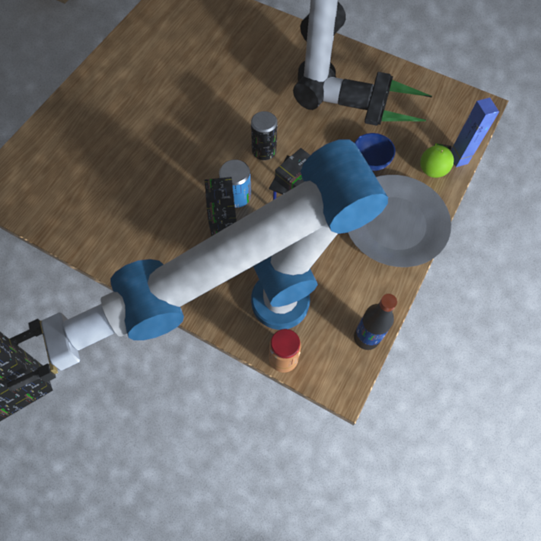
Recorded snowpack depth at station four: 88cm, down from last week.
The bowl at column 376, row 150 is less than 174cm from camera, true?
yes
